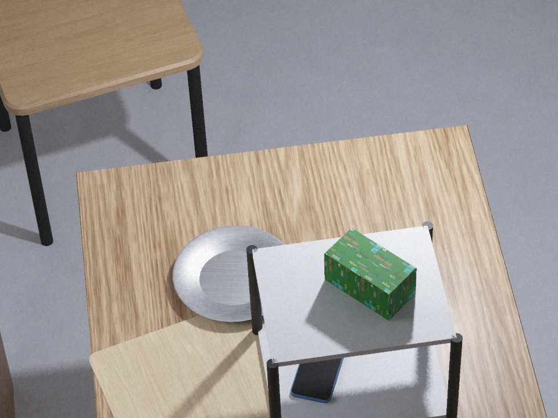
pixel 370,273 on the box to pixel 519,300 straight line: 4 ft
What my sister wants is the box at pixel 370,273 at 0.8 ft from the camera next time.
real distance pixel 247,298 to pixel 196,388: 0.7 ft
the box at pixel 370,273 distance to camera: 9.7 ft
